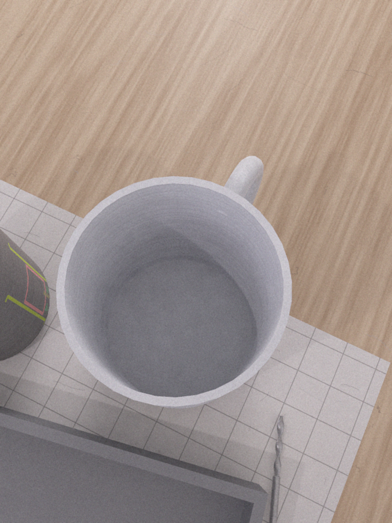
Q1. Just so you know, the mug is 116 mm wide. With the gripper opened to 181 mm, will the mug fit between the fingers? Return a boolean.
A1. True

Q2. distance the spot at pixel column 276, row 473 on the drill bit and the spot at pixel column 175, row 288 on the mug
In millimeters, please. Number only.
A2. 152

